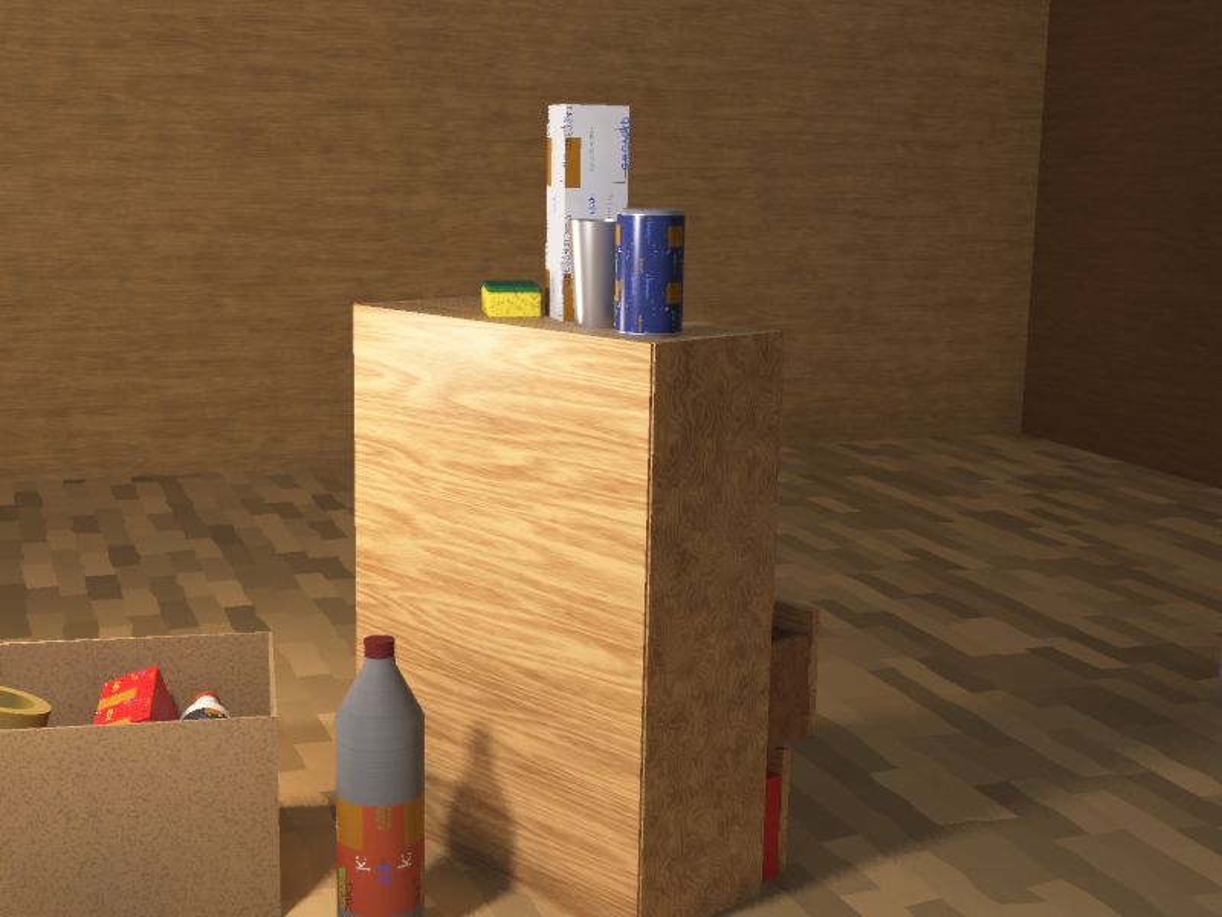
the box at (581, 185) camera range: 1.7 meters
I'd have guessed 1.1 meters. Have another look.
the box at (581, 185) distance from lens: 1.7 meters
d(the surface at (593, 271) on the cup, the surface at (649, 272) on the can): 0.1 meters
